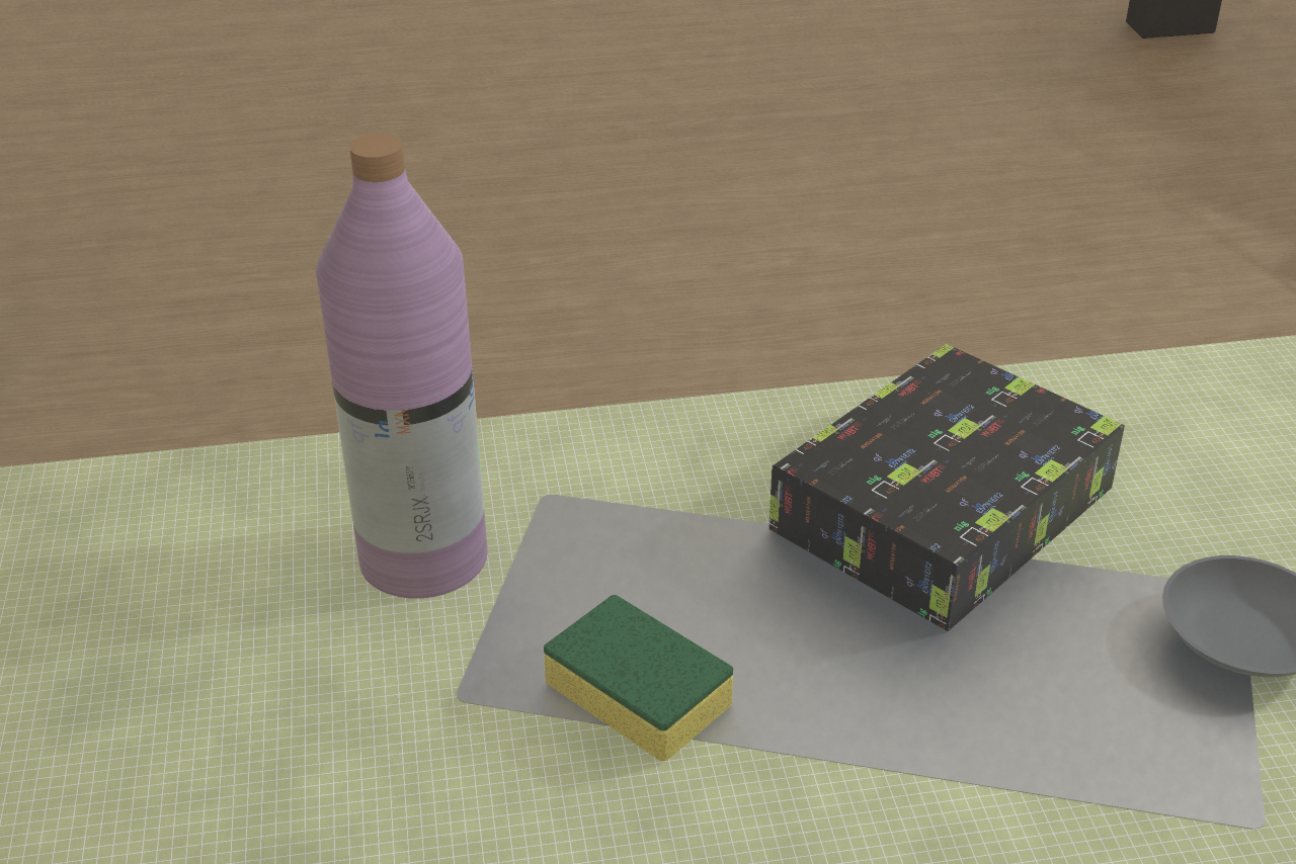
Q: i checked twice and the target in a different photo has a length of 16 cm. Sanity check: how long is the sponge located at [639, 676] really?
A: approximately 10.6 cm
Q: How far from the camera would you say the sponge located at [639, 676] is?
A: approximately 98.5 cm
